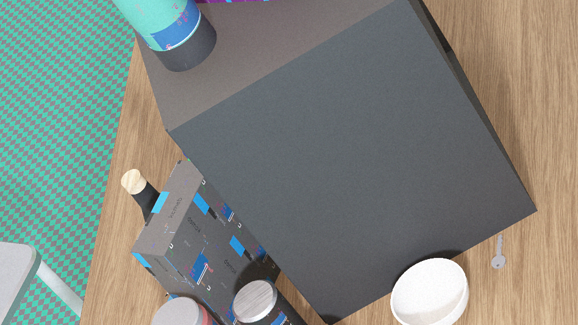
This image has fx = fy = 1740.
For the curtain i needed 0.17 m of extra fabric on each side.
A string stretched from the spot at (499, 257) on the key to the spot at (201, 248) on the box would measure 0.39 m.
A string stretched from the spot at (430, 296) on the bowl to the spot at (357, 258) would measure 0.11 m.
